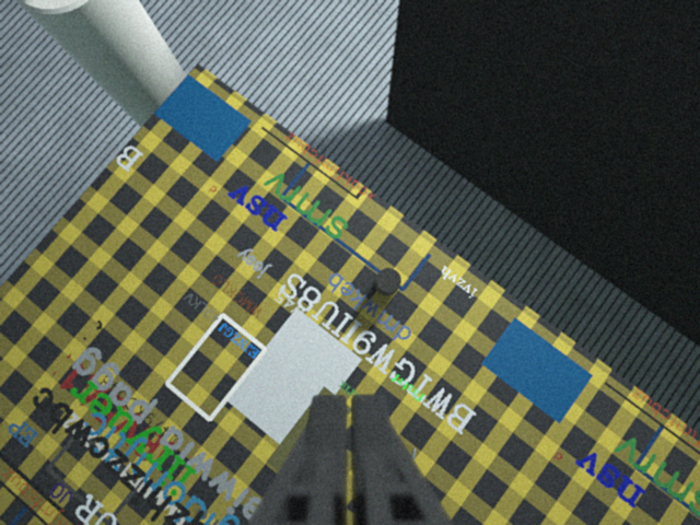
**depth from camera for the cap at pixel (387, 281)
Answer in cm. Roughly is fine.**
roughly 39 cm

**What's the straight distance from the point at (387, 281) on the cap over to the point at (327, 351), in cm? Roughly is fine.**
roughly 7 cm

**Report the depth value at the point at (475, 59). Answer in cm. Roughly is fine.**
roughly 79 cm

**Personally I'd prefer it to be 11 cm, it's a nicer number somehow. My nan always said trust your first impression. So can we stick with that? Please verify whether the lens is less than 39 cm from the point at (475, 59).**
no

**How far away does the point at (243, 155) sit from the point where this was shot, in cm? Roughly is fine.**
roughly 44 cm

